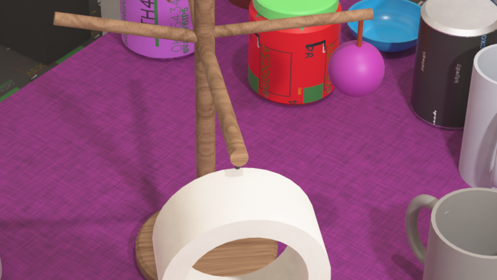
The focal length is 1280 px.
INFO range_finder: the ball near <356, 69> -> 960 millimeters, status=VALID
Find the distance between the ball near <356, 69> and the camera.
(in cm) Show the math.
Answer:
Distance from the camera ≈ 96.0 cm (your figure)
So the depth is 96.0 cm.
